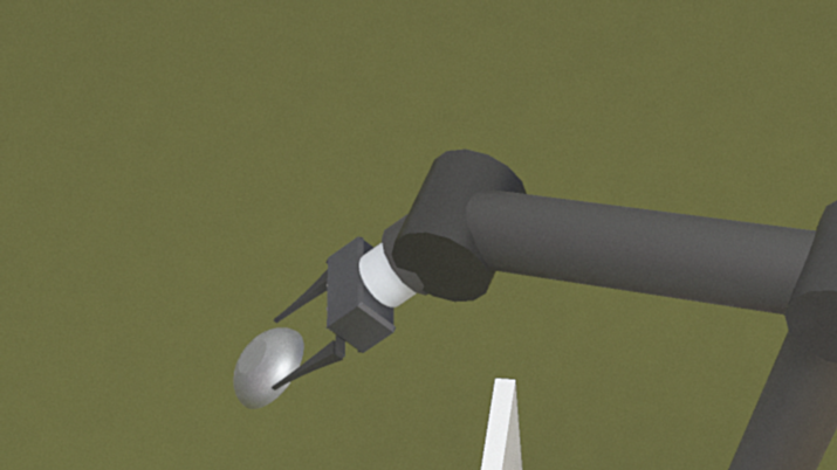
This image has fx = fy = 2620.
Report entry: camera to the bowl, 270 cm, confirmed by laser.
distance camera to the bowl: 270 cm
